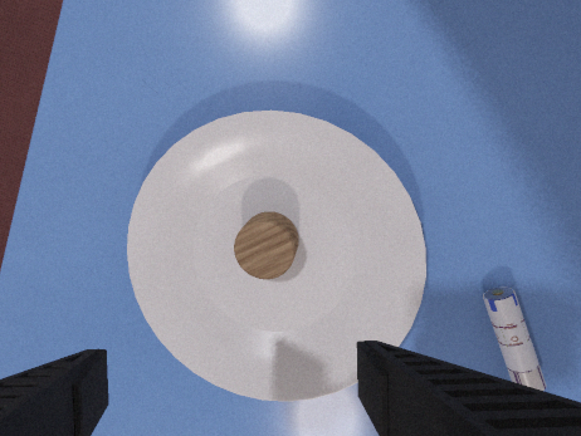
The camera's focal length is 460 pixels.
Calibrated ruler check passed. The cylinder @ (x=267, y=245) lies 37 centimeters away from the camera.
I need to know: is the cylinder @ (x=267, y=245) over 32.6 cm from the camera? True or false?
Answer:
True.
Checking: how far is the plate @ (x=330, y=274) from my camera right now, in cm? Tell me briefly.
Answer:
That's 40.7 cm.
